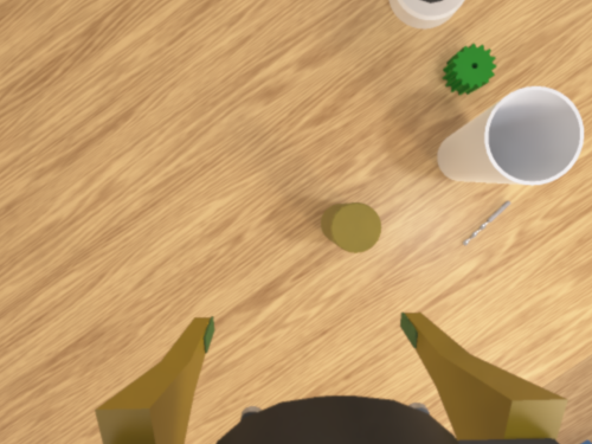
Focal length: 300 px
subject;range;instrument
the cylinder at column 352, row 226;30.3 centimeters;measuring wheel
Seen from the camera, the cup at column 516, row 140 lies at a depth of 34.5 centimeters.
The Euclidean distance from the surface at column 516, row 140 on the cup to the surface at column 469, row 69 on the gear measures 9.9 centimeters.
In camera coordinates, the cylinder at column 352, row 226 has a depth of 30.3 centimeters.
